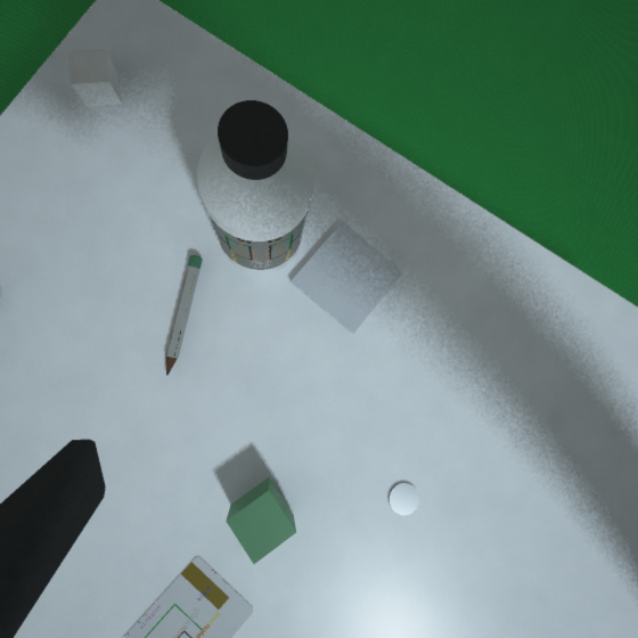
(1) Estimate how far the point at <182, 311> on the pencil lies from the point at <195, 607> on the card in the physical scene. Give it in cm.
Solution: approximately 19.9 cm
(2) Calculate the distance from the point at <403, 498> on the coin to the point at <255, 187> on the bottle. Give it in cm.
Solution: approximately 23.7 cm
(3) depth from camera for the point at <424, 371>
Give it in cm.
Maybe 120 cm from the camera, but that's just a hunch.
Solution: approximately 31.4 cm
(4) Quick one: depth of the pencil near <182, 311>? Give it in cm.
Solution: approximately 29 cm
